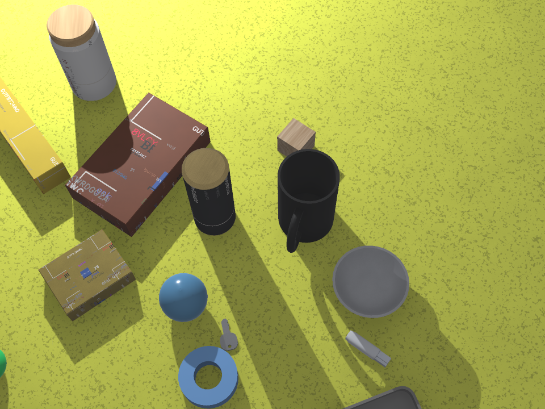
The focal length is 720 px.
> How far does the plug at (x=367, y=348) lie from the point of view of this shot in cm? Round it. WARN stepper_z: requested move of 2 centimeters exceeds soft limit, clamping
83
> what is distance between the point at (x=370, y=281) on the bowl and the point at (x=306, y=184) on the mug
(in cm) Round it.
14
